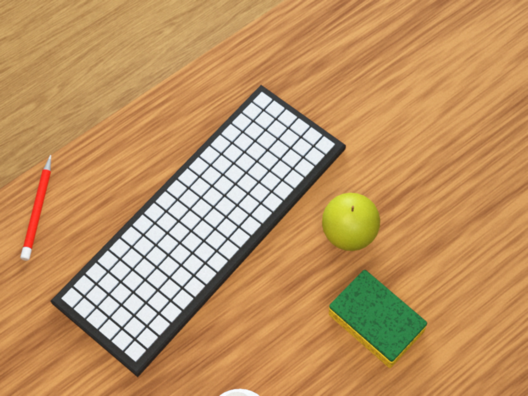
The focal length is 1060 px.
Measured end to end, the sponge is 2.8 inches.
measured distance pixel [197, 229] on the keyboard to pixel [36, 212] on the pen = 5.7 inches.
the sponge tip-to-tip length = 2.8 inches.
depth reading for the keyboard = 36.2 inches.
